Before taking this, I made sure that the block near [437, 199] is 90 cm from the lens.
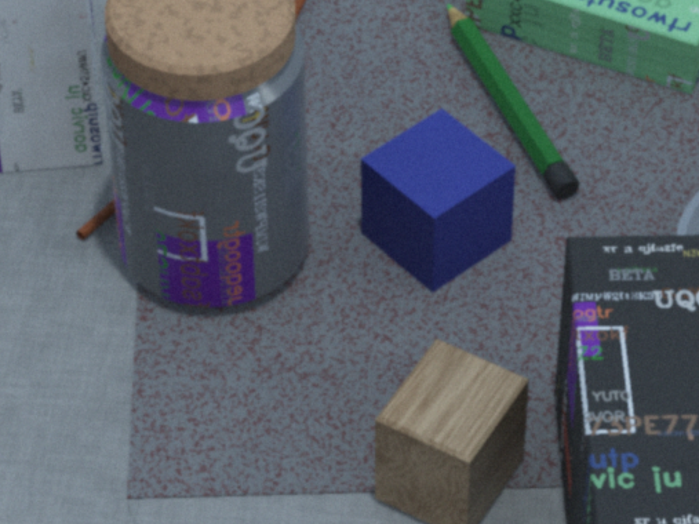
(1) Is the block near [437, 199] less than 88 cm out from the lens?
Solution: No.
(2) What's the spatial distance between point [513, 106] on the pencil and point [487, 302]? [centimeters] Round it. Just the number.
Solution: 9
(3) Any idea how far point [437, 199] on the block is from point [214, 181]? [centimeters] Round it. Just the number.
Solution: 8
